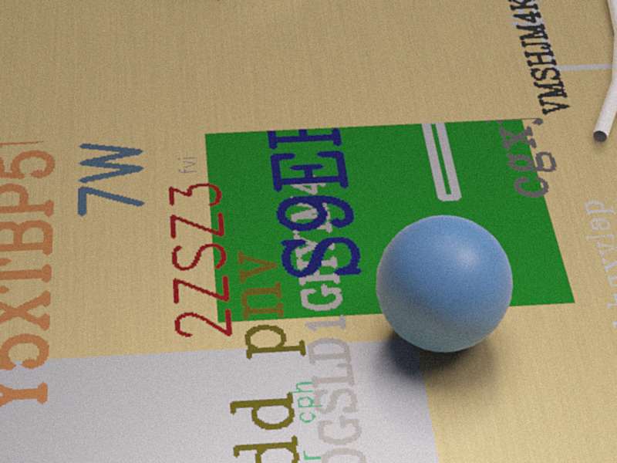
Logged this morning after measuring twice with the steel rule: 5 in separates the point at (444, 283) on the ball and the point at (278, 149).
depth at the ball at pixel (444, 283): 21 in.
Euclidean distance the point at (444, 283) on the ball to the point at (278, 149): 5 in.
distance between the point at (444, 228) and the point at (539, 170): 4 in.
